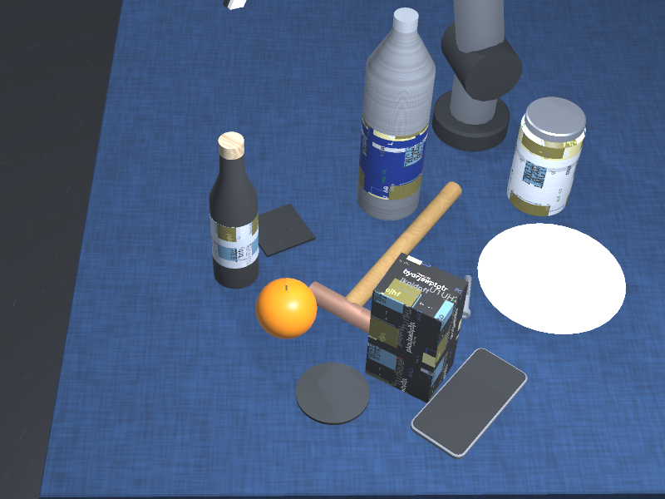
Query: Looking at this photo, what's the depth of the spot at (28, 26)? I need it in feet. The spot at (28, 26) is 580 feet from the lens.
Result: It looks closer to 9.4 feet, so I'd double-check that 580 feet.
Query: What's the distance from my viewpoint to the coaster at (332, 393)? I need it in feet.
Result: roughly 4.4 feet
